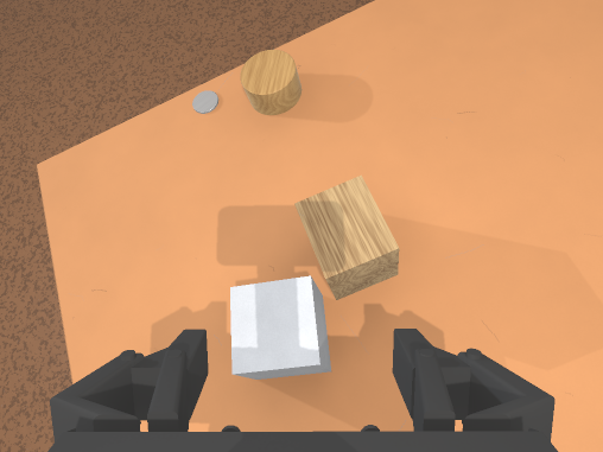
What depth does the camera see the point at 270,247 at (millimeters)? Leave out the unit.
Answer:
281
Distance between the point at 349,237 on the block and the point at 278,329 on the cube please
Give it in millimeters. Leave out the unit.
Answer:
57
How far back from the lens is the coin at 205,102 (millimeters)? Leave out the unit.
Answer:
334
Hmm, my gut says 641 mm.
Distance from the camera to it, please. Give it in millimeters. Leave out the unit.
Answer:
334
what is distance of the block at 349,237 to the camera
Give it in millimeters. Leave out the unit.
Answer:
223
